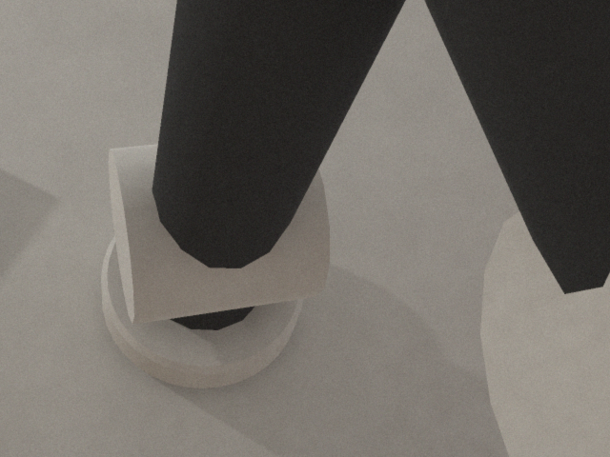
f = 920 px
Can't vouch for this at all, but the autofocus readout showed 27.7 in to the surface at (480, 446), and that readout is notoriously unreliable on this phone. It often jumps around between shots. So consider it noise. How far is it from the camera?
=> ~25.1 in
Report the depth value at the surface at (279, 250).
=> ~20.8 in
